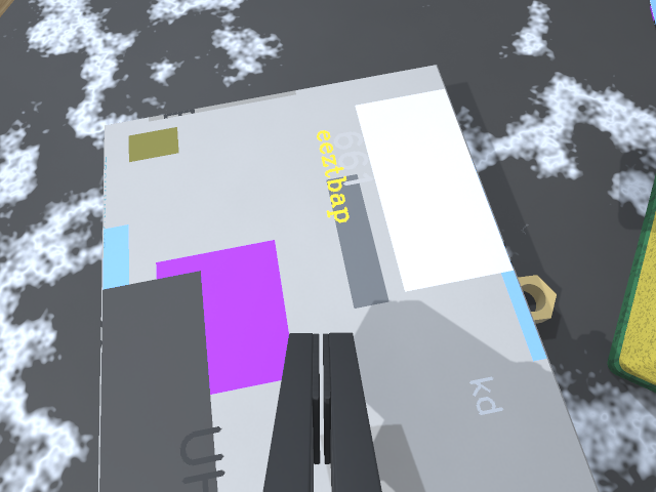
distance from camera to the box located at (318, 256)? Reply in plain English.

Along the camera's viewing axis, the box located at (318, 256) is 0.14 m out.

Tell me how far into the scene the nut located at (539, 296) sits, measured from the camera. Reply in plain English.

The camera is separated from the nut located at (539, 296) by 0.155 m.

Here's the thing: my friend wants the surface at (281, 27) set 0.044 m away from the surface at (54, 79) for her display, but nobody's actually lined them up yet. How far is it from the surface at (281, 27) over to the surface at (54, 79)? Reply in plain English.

The distance from the surface at (281, 27) to the surface at (54, 79) is 0.118 m.

